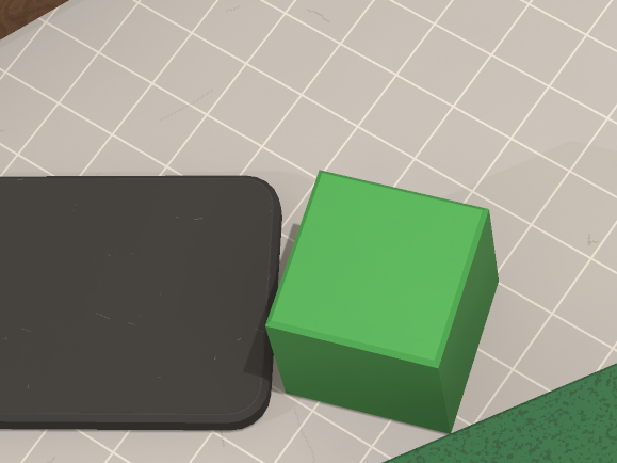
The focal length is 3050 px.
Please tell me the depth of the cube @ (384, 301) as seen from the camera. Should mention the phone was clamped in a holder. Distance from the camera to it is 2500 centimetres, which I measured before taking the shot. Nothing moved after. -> Roughly 74.5 centimetres. The 2500 centimetres figure must have the wrong number or unit.
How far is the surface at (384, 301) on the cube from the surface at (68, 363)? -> Approximately 9.2 centimetres.
